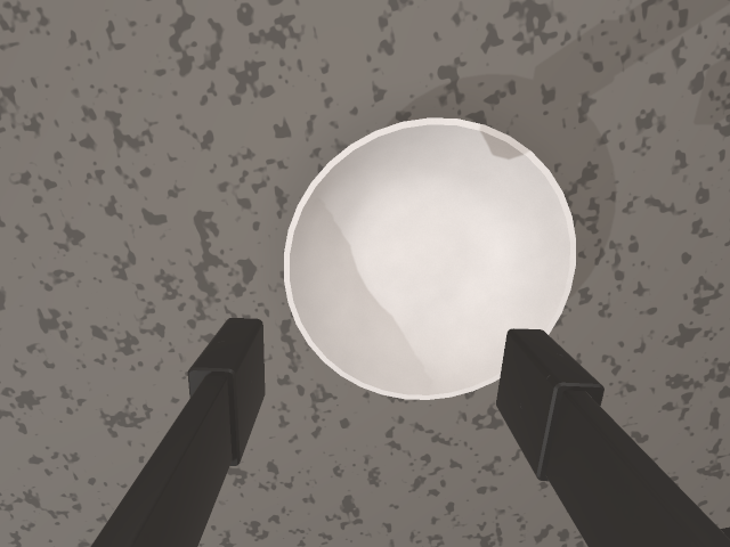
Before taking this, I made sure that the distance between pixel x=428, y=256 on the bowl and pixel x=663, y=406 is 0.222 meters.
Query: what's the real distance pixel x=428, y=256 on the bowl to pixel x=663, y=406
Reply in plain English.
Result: The stated value is 0.222 meters.
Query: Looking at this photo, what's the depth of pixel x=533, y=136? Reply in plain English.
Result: 0.266 meters.
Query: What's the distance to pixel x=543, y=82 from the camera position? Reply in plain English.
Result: 0.258 meters from the camera.
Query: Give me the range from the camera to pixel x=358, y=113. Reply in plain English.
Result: That's 0.256 meters.
